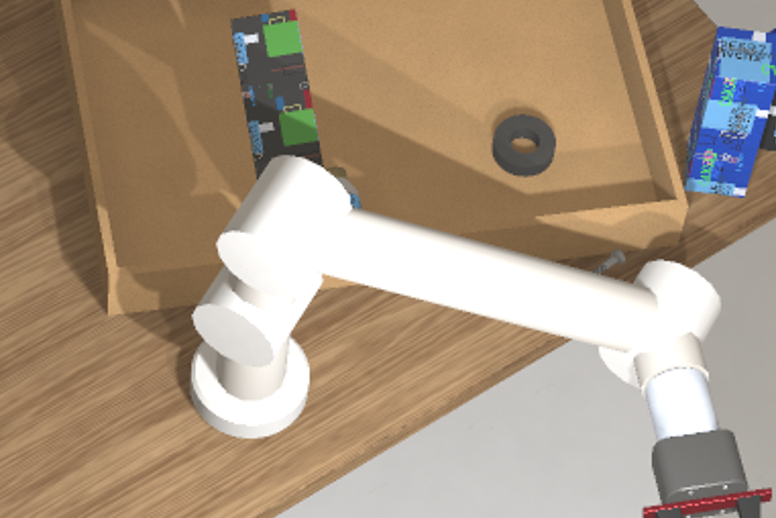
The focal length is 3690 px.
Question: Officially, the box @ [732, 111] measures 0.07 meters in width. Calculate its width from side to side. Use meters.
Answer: 0.07 meters.

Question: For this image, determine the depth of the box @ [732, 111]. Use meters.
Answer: 3.73 meters.

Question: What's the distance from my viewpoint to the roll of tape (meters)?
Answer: 3.86 meters.

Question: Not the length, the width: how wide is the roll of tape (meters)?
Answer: 0.06 meters.

